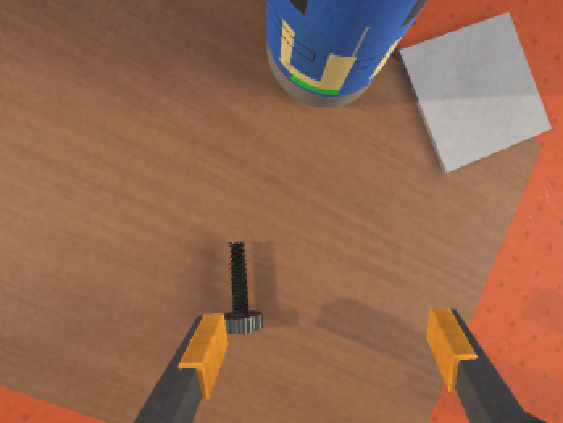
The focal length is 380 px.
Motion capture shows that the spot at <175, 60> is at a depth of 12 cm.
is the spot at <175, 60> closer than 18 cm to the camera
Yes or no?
Yes.

